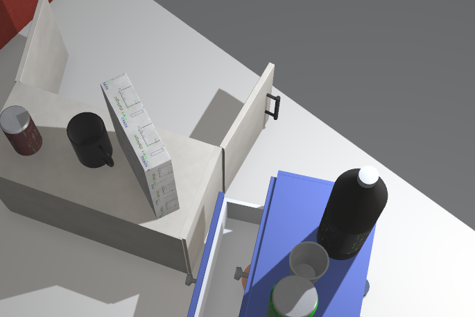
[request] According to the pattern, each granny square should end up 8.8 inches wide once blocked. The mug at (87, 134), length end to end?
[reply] about 4.9 inches
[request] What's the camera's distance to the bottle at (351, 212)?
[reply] about 46.7 inches
